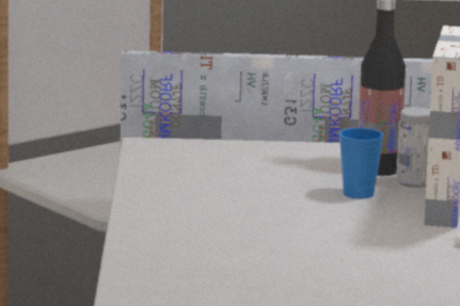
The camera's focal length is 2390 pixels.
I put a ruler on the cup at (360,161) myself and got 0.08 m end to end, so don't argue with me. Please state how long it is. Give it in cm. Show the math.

Actual size = 8.0 cm, as given
Answer: 8.0 cm
